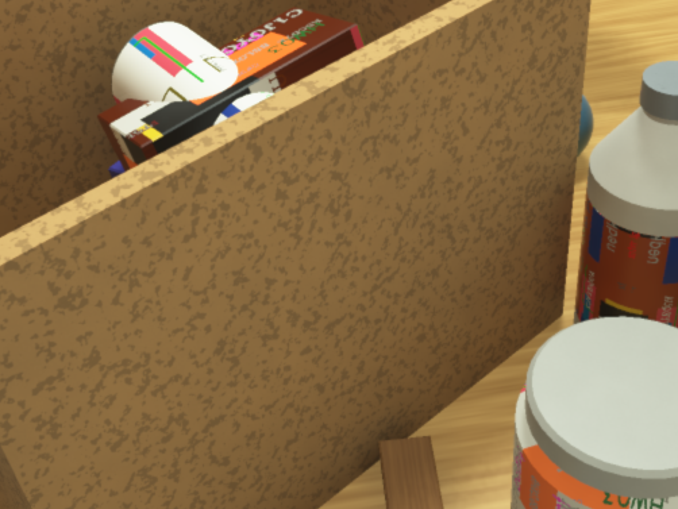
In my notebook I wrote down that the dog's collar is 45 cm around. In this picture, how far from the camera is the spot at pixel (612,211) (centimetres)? roughly 46 cm
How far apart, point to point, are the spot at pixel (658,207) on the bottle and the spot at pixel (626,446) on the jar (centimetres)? roughly 16 cm
